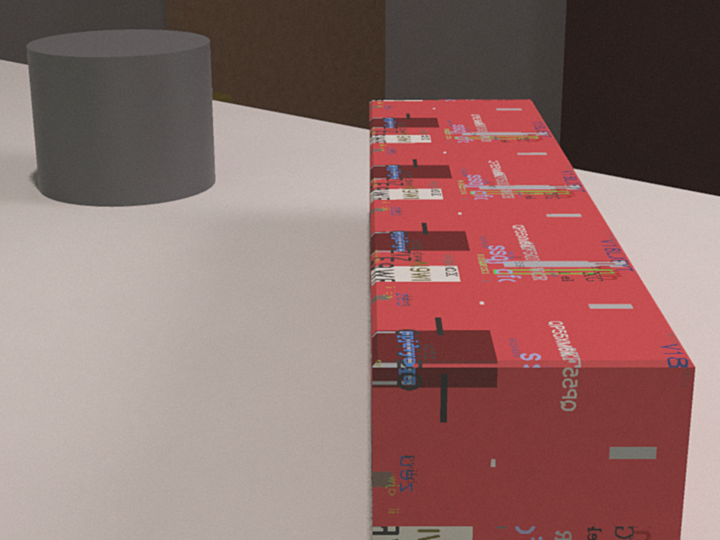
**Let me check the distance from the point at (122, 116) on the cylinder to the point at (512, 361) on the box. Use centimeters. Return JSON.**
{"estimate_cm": 23.1}

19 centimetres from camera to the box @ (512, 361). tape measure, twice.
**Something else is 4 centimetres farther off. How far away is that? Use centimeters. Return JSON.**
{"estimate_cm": 23}

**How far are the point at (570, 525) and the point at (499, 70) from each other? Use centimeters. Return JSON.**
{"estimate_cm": 305.7}

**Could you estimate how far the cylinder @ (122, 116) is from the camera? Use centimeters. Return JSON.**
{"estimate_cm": 39.6}

